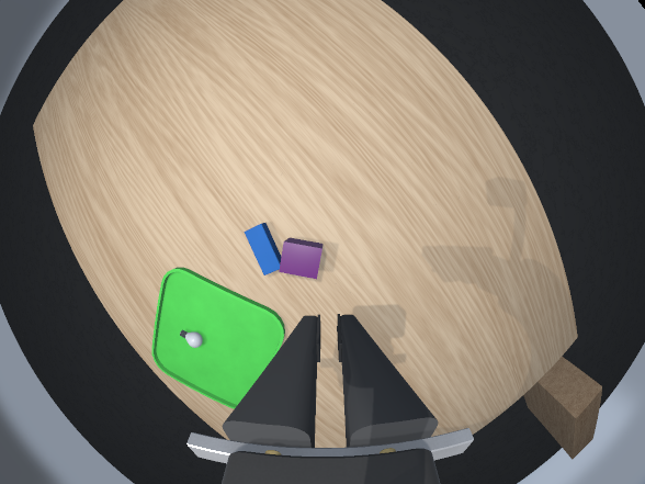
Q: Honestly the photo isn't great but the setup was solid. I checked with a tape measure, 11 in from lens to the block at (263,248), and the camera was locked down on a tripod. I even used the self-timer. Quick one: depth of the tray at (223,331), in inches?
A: about 12.4 in
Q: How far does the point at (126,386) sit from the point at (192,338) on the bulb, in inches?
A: about 55.9 in
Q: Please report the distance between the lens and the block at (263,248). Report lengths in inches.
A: 11 in
